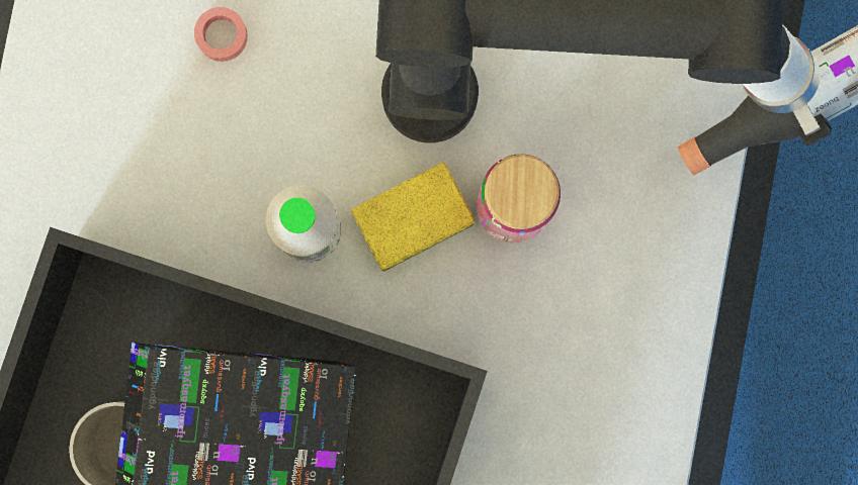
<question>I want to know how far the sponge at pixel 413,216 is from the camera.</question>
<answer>1.65 meters</answer>
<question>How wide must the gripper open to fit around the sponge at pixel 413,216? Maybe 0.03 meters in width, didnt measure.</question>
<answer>0.06 meters</answer>
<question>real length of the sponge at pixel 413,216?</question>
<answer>0.1 meters</answer>
